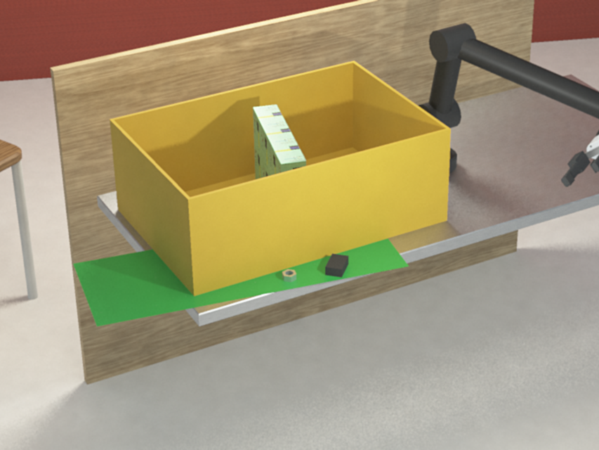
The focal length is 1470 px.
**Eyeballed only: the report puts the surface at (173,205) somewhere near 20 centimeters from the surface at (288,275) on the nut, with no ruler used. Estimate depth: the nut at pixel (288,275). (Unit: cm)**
About 297 centimetres

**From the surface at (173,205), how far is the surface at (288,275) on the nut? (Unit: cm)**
About 27 centimetres

